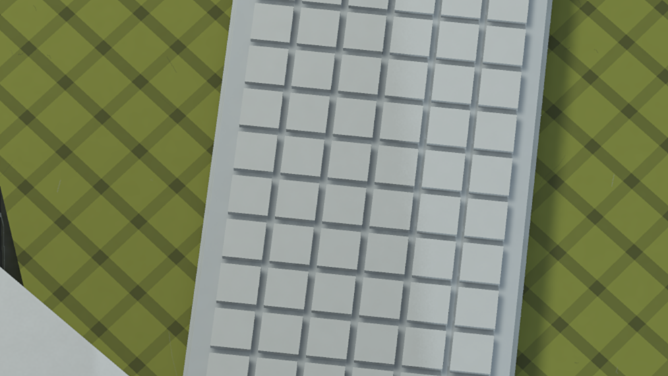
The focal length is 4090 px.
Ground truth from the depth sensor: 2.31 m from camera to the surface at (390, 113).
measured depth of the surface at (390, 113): 2.31 m
